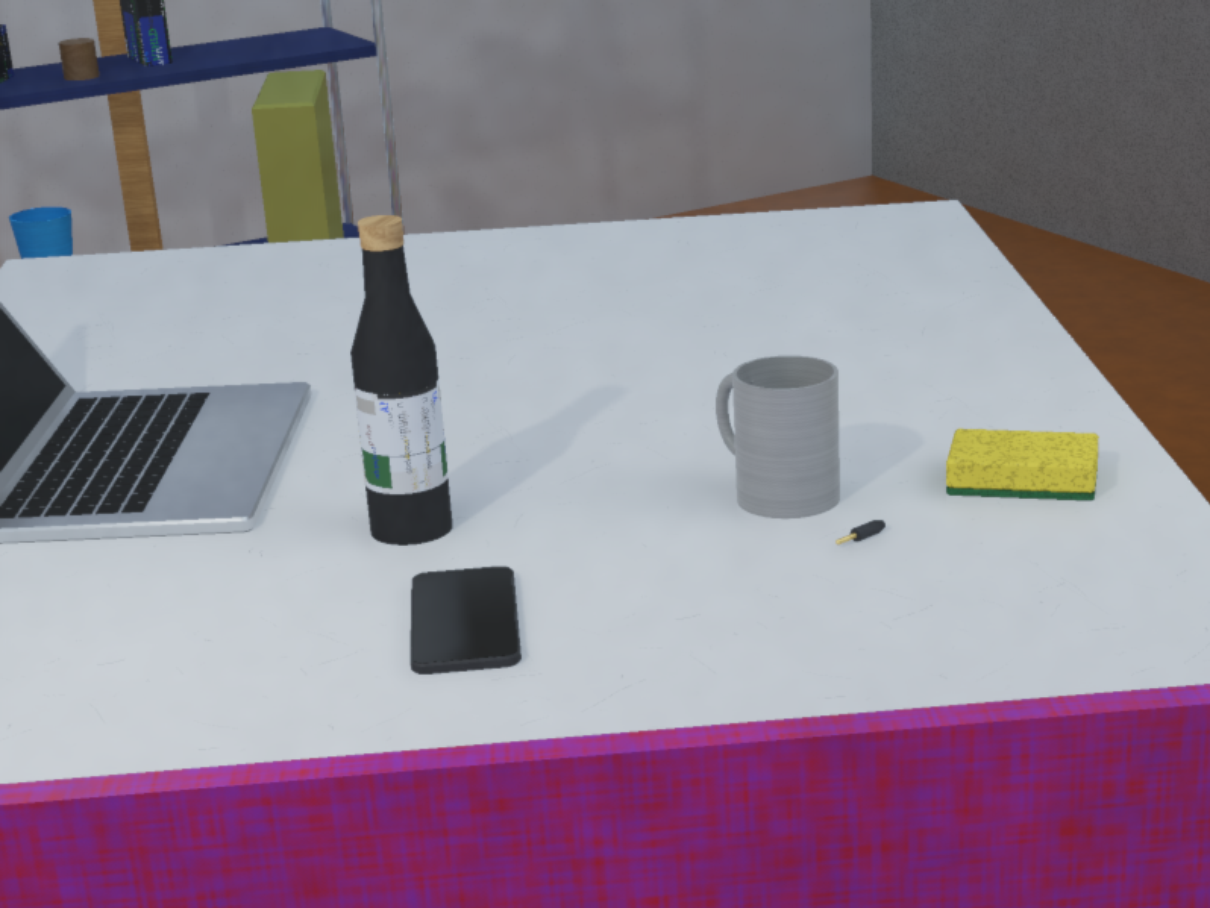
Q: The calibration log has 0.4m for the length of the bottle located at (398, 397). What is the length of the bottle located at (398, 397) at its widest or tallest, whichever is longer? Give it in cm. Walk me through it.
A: Physical size = 40.0 cm (as stated)
Answer: 40.0 cm
